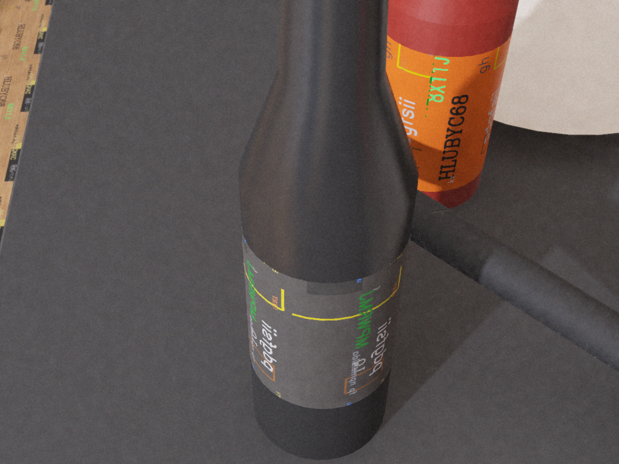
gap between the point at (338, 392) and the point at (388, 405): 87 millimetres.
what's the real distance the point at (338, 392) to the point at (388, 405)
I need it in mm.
Taking depth into account, the point at (338, 392) and the point at (388, 405) are 87 millimetres apart.
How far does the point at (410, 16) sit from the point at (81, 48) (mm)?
The point at (81, 48) and the point at (410, 16) are 399 millimetres apart.
